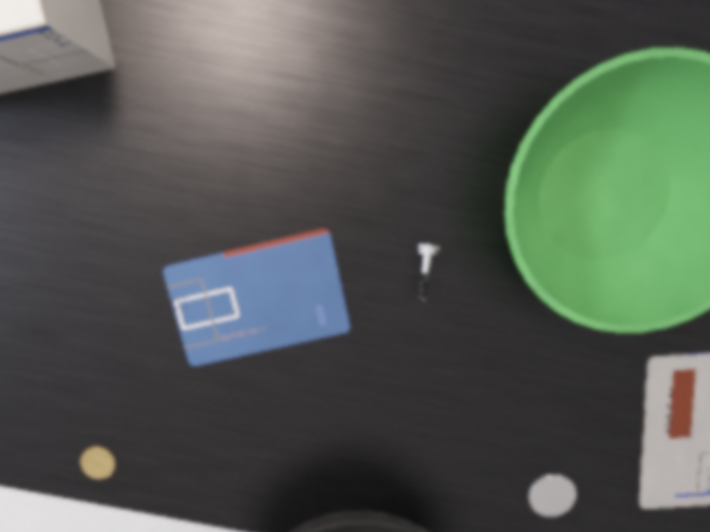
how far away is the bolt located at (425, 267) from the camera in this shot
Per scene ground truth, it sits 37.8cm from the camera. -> 37.8cm
